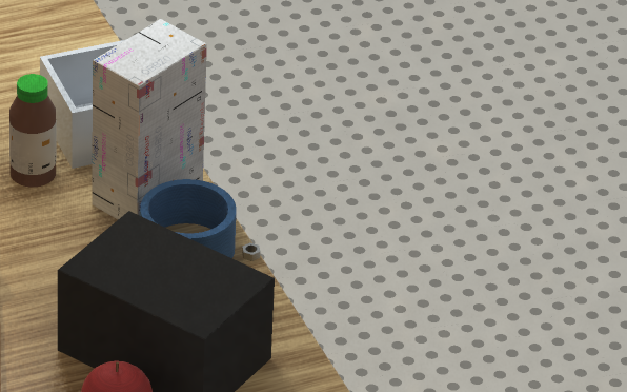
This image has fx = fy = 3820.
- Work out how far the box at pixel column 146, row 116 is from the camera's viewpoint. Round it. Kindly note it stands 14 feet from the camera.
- 14 feet
